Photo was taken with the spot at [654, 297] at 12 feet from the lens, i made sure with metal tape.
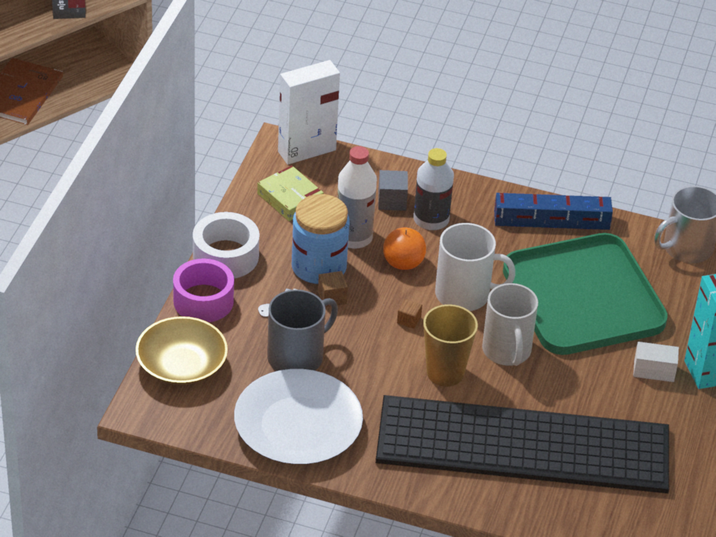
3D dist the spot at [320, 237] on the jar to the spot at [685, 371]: 2 feet
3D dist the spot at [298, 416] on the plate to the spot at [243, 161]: 2 feet
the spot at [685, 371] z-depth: 12 feet
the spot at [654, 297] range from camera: 12 feet
